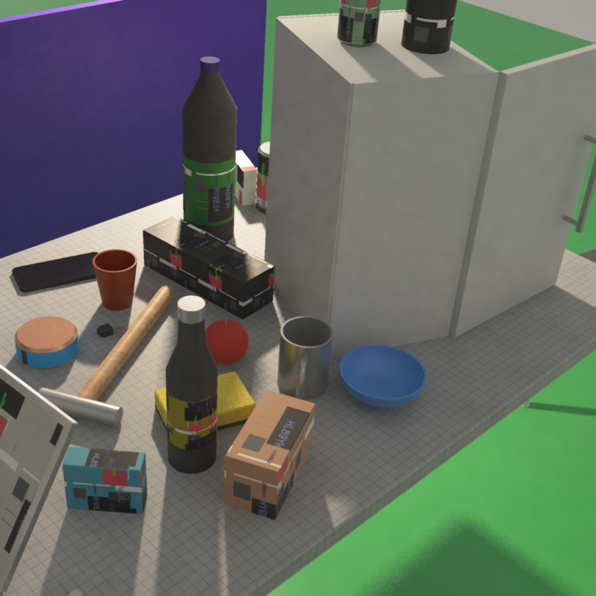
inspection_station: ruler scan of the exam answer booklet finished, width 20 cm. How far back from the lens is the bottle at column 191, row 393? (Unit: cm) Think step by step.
True span ≈ 5.8 cm
Endpoints: (165, 384), (217, 384)
Span in the image = 217 − 165 = 52 px
Focal length ≈ 890 px
Distance from the camera = focal length × true span ÷ span in the image = 890 × 5.8 ÷ 52 = 99.3 cm
